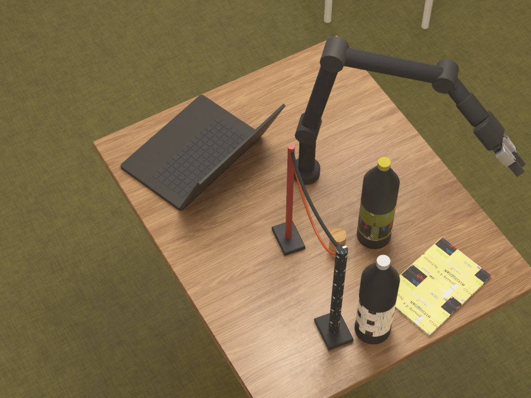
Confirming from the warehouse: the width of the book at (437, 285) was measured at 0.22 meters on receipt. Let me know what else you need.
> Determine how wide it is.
0.22 meters
